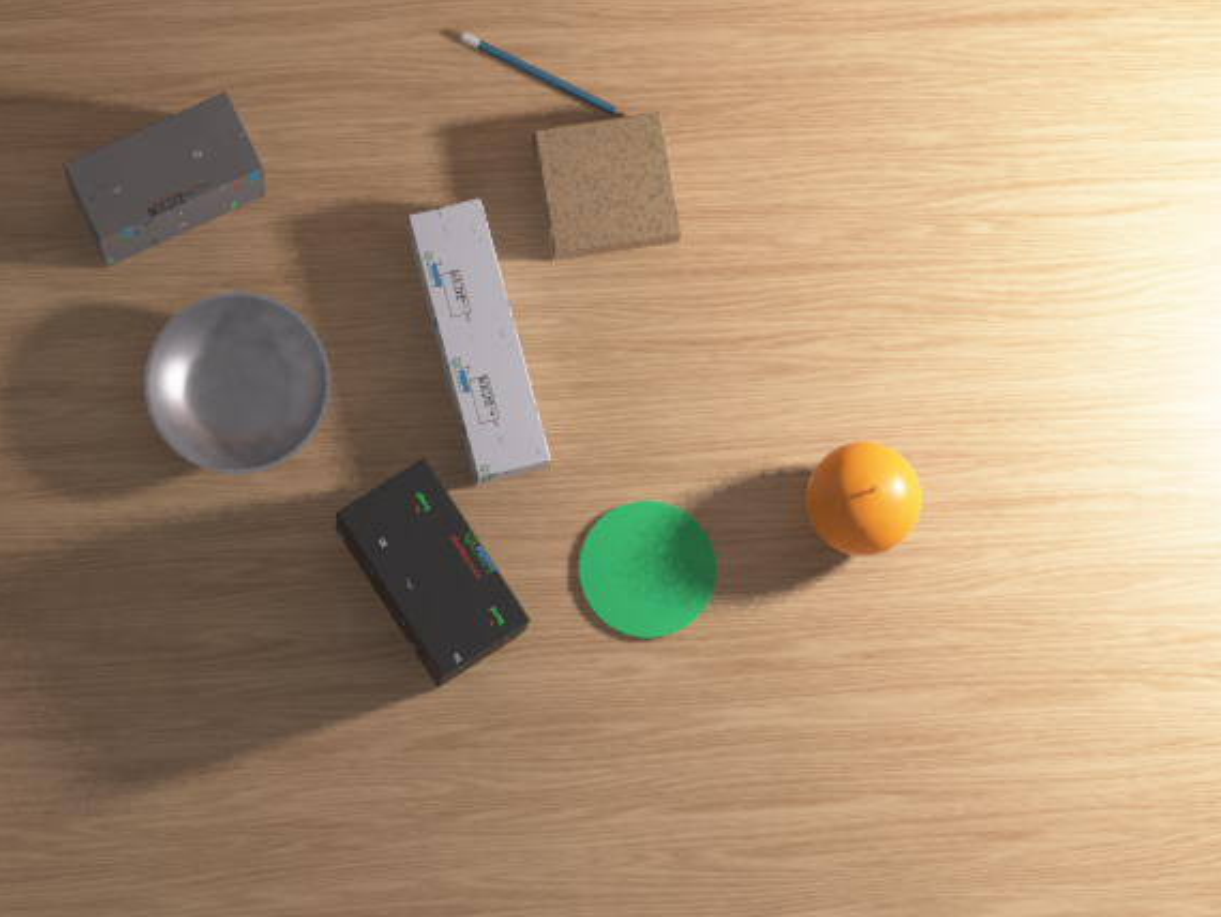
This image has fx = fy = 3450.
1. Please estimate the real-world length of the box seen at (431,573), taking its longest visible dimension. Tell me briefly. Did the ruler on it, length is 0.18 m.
0.18 m, going by the figure you gave.
